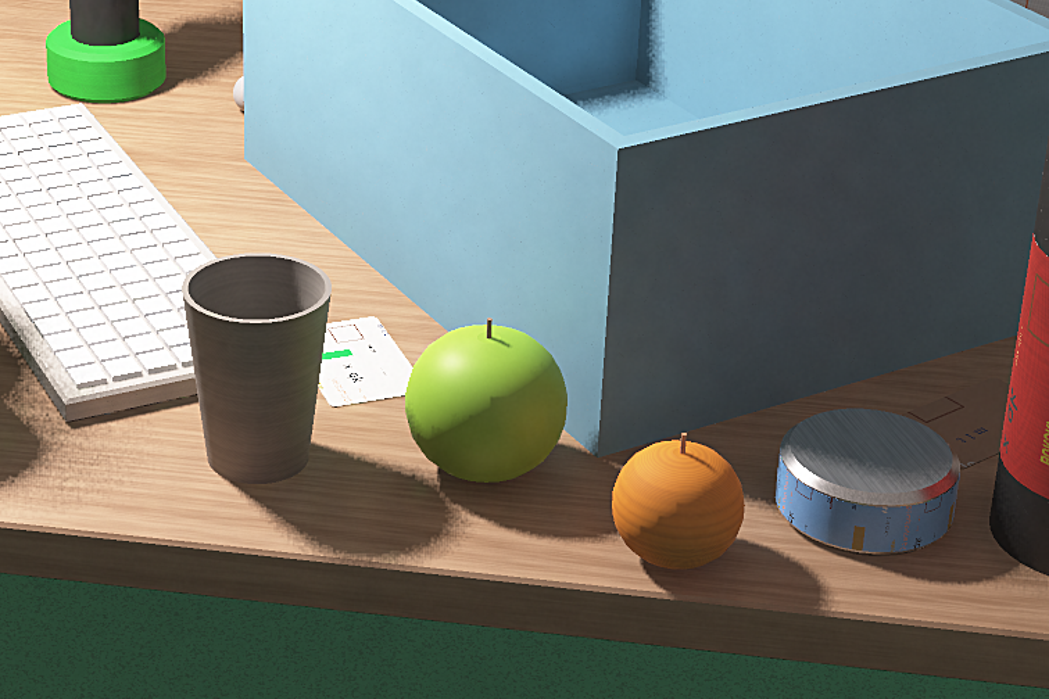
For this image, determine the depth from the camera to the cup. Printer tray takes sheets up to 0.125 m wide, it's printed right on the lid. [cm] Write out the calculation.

Physical span ≈ 11.3 cm
Opposite edges: (256, 253), (256, 483)
Apparent span = 483 - 253 = 230 px
Focal length ≈ 2430 px
Distance from the camera = focal length * physical span / apparent span = 2430 * 11.3 / 230 = 119.4 cm
